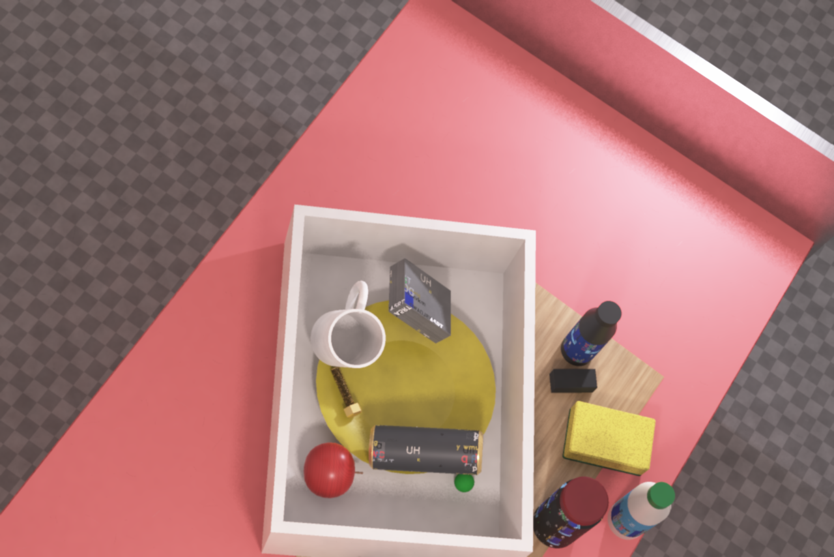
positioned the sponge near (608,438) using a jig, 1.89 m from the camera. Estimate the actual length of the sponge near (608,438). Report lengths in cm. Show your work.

Depth = 189.0 cm (your figure)
Edge pixels: (566, 428), (652, 448)
Apparent size = √((652 − 566)² + (448 − 428)²) = 88 px
Focal length ≈ 1540 px
Actual size = depth × apparent size / focal length = 189.0 × 88 / 1540 = 10.8 cm
